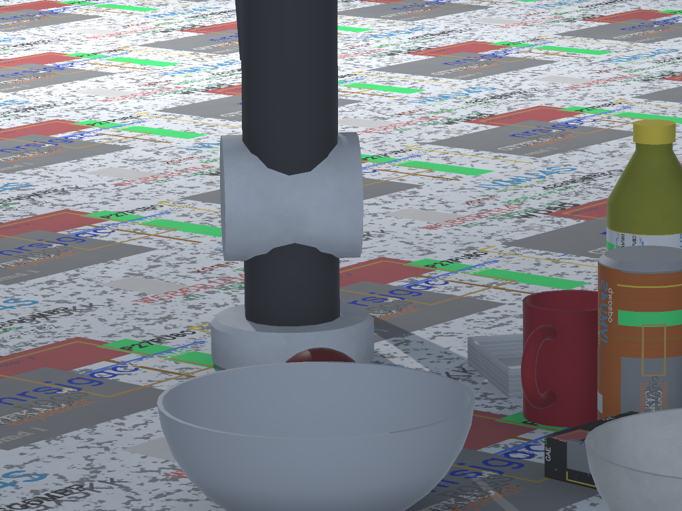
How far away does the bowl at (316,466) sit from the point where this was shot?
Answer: 1.9 m.
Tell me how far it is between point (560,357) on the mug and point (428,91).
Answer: 1.51 m.
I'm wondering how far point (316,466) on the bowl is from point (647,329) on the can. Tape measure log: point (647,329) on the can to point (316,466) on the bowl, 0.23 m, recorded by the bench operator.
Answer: 0.23 m.
